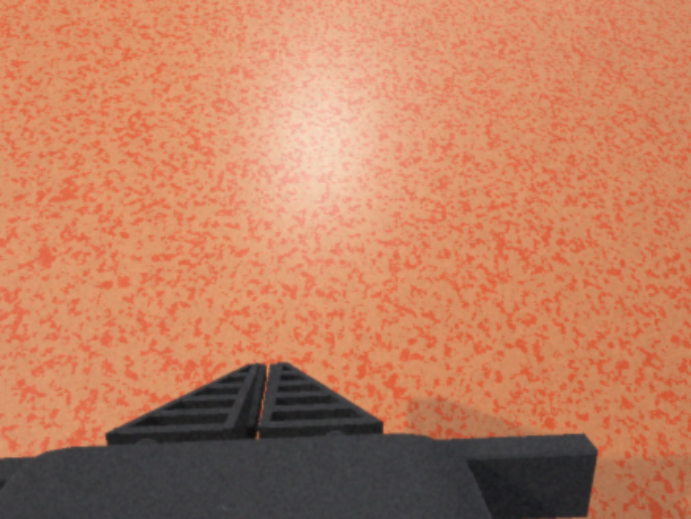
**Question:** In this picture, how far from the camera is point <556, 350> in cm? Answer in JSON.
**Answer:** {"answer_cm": 23}

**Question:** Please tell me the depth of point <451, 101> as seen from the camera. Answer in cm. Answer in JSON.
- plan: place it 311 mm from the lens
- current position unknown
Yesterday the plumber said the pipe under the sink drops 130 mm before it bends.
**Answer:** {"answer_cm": 31.4}

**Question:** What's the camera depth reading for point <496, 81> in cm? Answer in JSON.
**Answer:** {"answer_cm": 33}

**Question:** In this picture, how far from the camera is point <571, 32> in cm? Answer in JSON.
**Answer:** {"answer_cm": 37.2}

